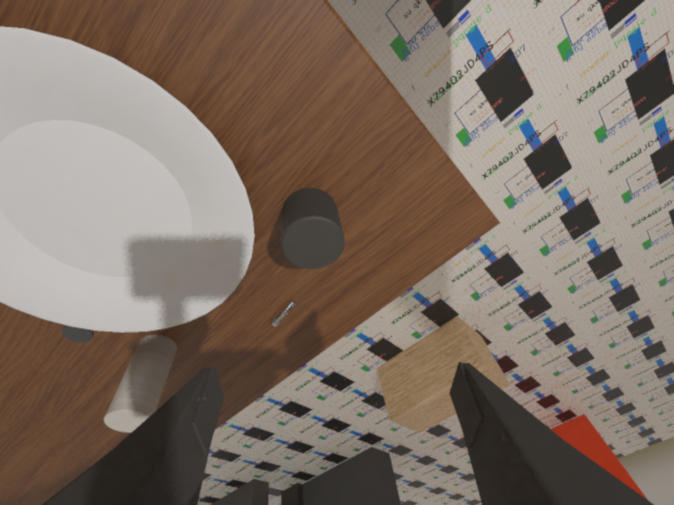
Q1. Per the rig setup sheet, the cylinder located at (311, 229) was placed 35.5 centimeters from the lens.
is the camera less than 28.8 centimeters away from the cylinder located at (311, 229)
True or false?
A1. False.

